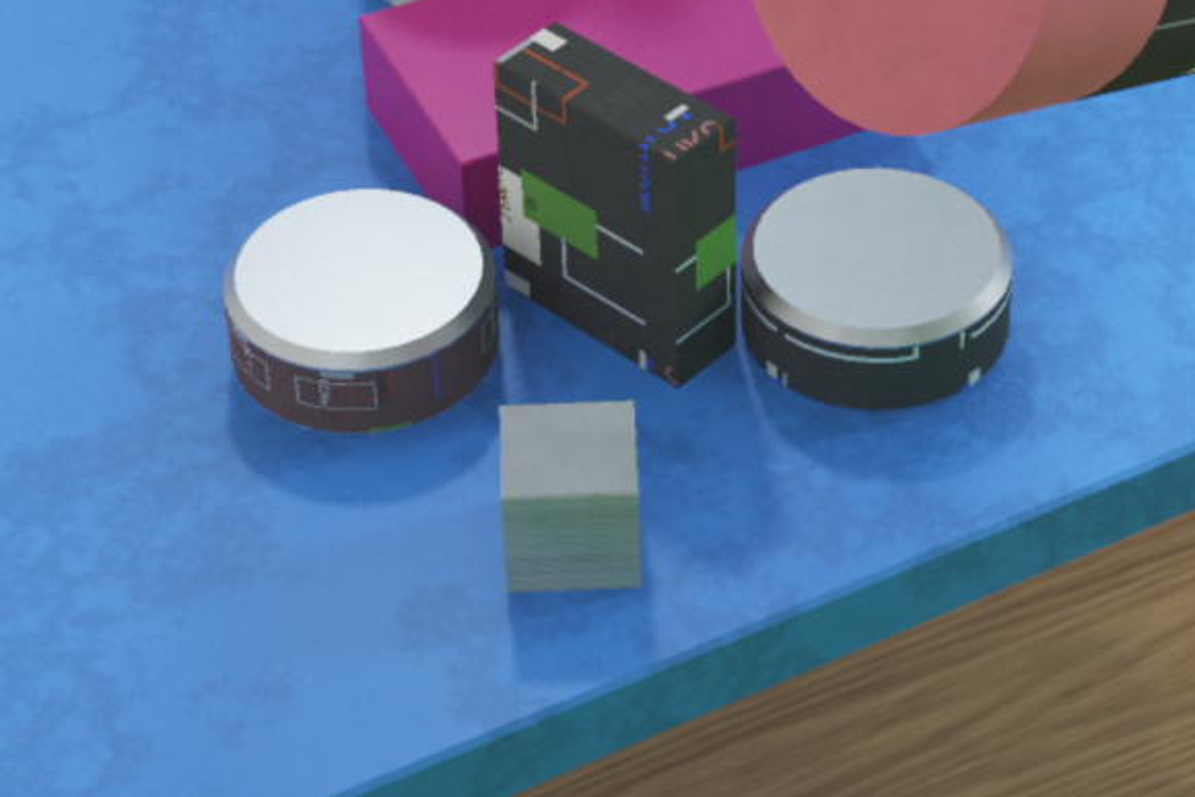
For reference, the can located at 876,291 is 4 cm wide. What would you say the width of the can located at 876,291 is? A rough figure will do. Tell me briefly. 4 cm wide.
